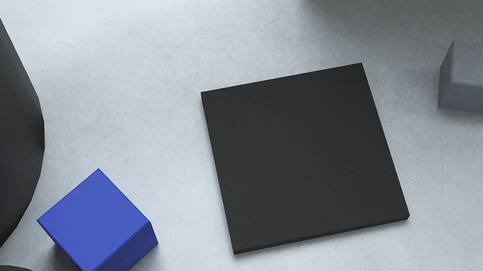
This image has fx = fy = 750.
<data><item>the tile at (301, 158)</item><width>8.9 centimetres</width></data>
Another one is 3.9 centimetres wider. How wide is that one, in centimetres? 12.8 centimetres
